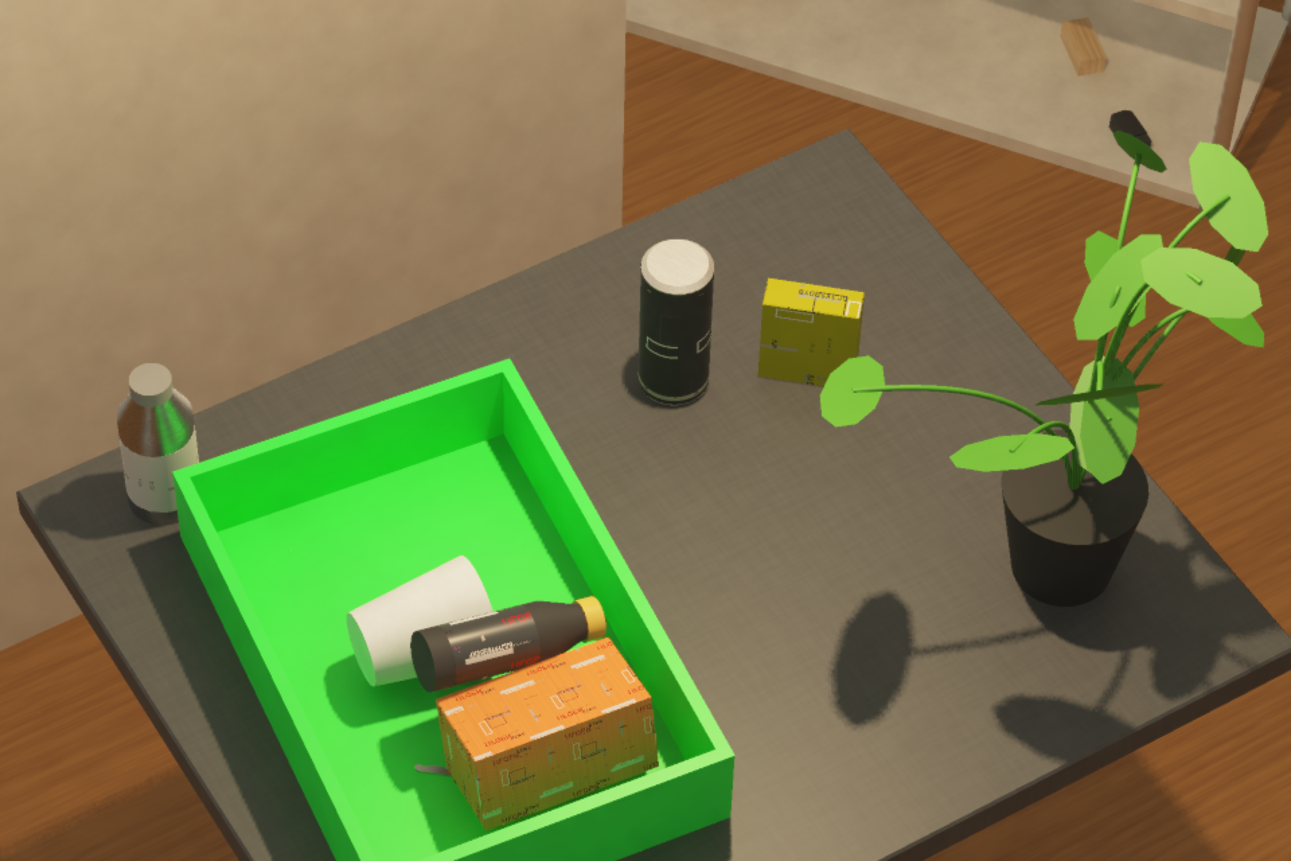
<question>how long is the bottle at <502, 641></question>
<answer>0.14 m.</answer>
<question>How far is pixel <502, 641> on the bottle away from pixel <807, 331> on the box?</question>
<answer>0.38 m.</answer>
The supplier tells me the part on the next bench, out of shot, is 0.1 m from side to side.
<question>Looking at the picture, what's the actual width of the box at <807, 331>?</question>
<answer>0.07 m.</answer>
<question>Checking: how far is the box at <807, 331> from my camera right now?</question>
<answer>2.83 m.</answer>
